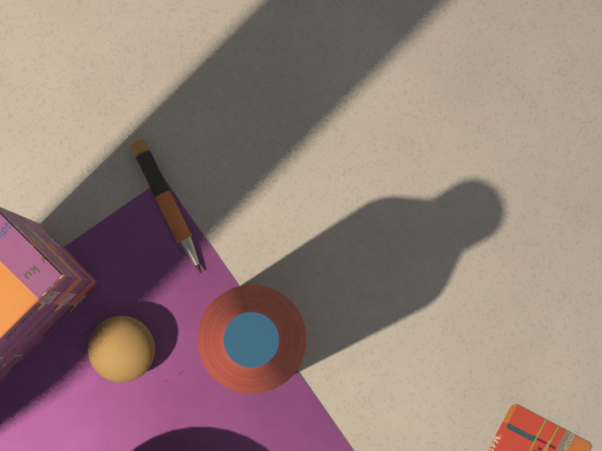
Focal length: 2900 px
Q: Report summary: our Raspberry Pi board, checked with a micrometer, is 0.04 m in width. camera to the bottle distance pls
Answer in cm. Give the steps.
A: Real size ≈ 6.1 cm
Edge pixels: (197, 339), (306, 339)
Size in the image = 306 − 197 = 109 px
Distance from the camera = focal length × real size / size in the image = 2900 × 6.1 / 109 = 162.3 cm
